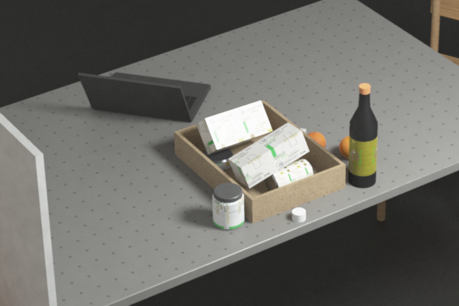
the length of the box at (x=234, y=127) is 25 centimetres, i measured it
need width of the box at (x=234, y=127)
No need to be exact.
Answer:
approximately 12 centimetres
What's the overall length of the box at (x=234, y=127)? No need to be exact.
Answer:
25 centimetres
